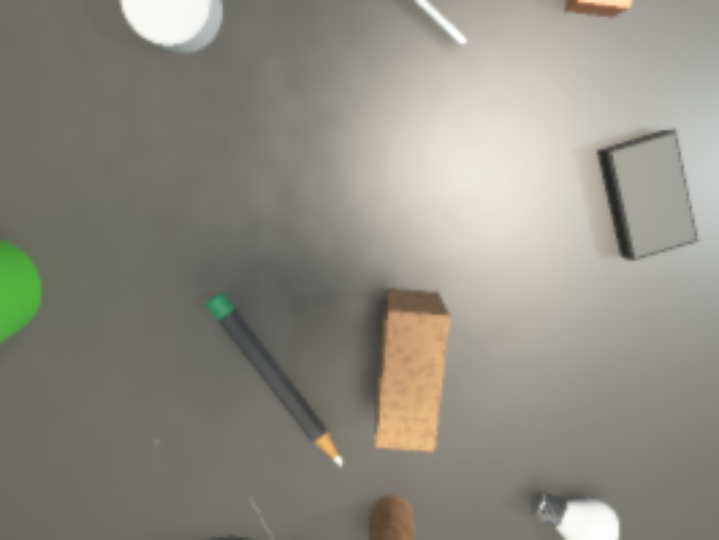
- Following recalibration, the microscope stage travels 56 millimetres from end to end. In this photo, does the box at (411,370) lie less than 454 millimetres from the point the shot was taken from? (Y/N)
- Y
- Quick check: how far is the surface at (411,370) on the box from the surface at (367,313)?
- about 63 millimetres
